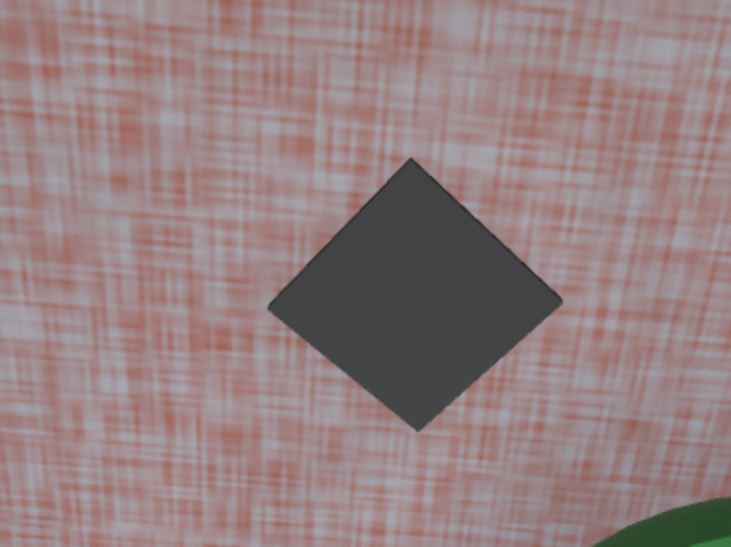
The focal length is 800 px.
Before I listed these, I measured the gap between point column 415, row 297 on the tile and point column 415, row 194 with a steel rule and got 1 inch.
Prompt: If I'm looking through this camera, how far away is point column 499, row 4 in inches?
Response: 6.5 inches

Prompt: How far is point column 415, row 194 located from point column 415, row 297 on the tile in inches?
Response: 1 inch

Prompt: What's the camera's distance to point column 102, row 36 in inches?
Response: 6.9 inches

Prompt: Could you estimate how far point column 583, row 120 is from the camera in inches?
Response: 6.8 inches

